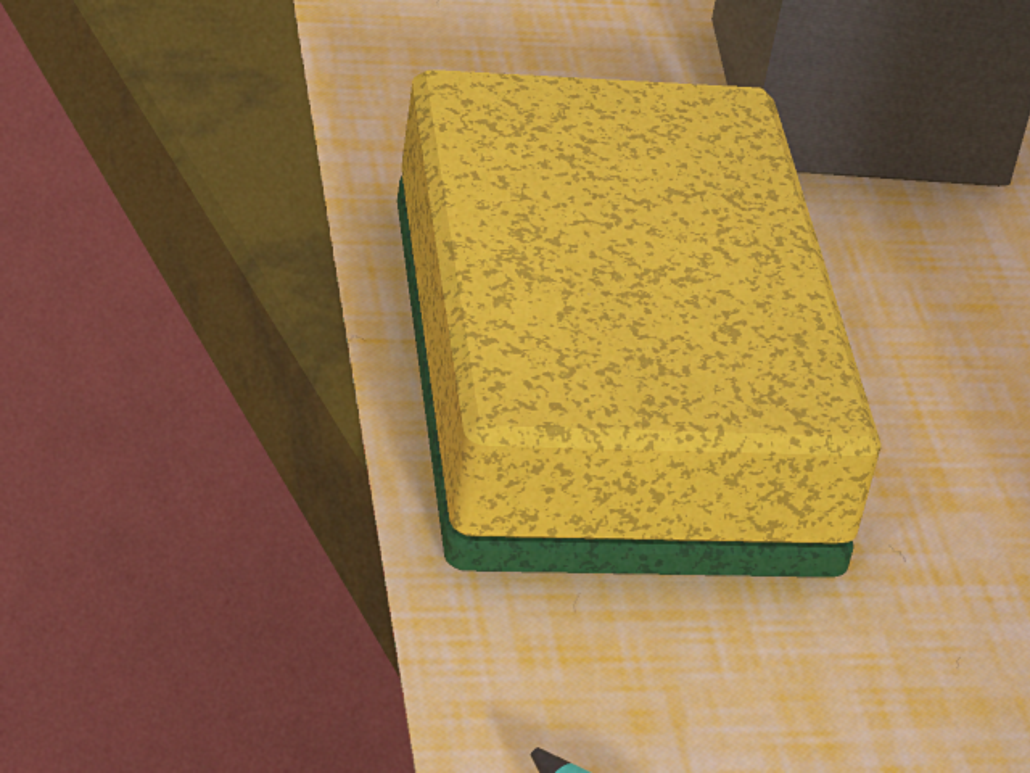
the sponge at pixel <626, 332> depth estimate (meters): 0.436
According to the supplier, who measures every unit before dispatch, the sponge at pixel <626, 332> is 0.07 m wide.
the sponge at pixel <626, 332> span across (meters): 0.07
